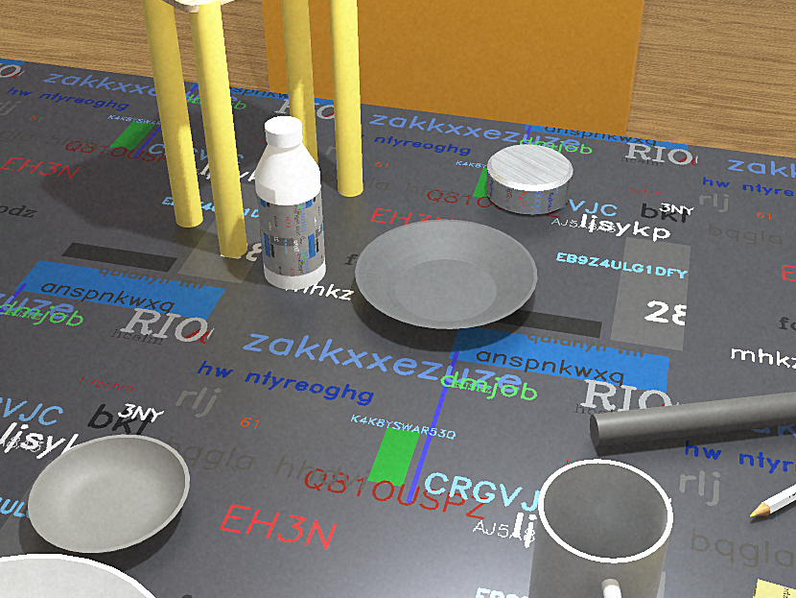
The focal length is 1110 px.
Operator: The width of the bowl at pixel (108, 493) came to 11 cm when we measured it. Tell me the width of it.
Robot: 11 cm.
